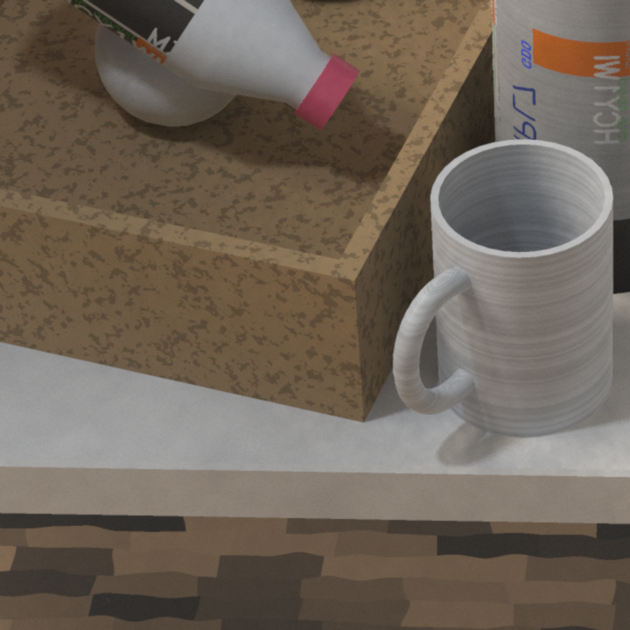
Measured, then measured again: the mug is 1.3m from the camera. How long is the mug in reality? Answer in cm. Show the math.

Distance from the camera = 130.0 cm (as stated)
Edges: (502, 435), (504, 141)
Span in pixels = sqrt((504 - 502)^2 + (435 - 141)^2) = 294 px
Focal length ≈ 3350 px
True span = distance from the camera * span in pixels / focal length = 130.0 * 294 / 3350 = 11.4 cm
